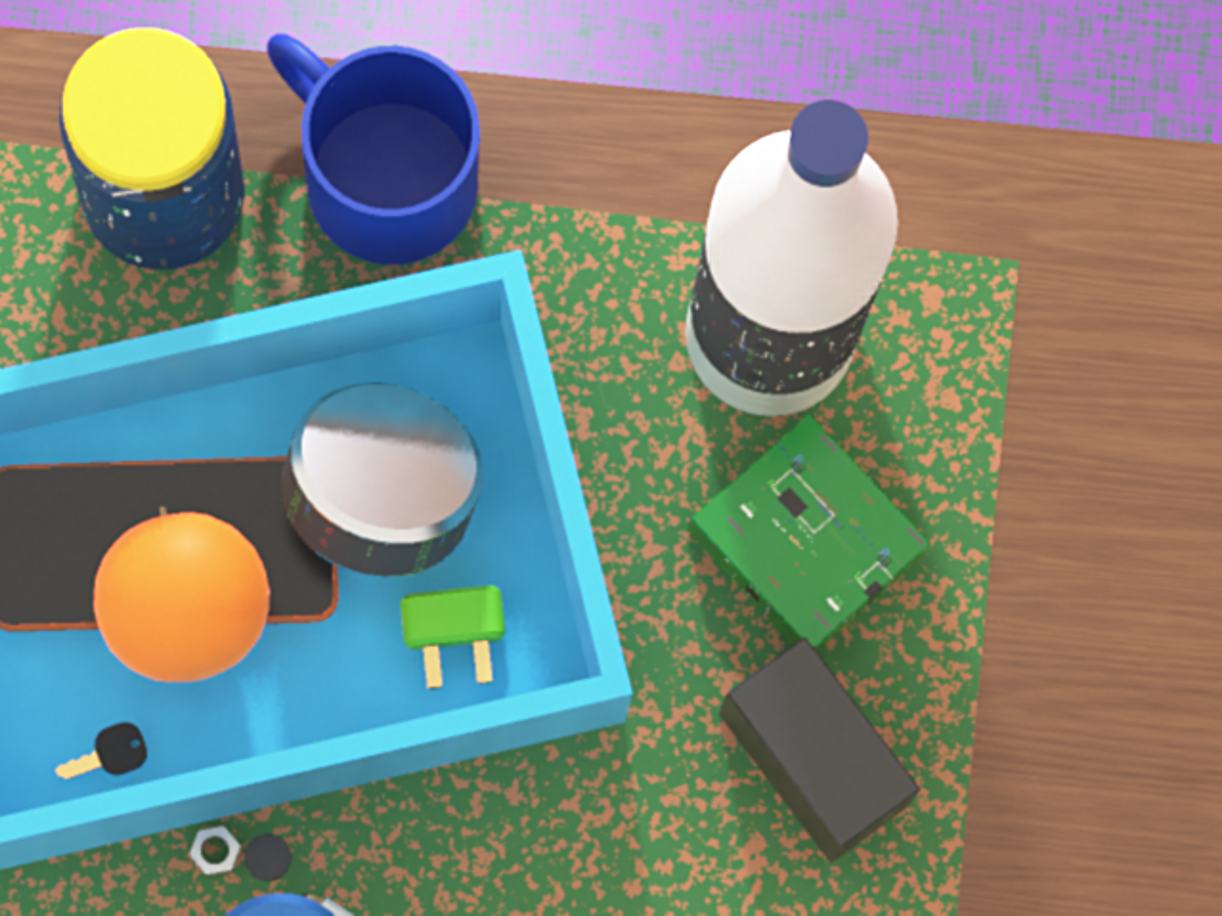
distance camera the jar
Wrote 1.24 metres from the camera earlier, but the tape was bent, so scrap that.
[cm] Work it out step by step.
Actual size ≈ 7.2 cm
Edges: (69, 166), (236, 132)
Apparent size = sqrt((236 - 69)^2 + (166 - 132)^2) = 170 px
Focal length ≈ 4330 px
Distance = focal length * actual size / apparent size = 4330 * 7.2 / 170 = 183.4 cm
